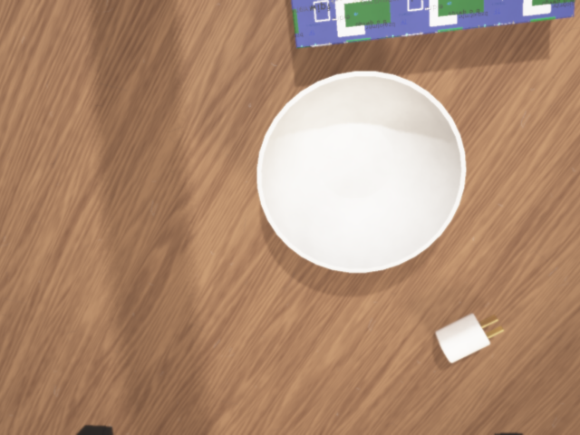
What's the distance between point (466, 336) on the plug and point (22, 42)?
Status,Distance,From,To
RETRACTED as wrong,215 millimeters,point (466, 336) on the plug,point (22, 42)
444 millimeters
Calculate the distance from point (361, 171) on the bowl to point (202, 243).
155 millimeters
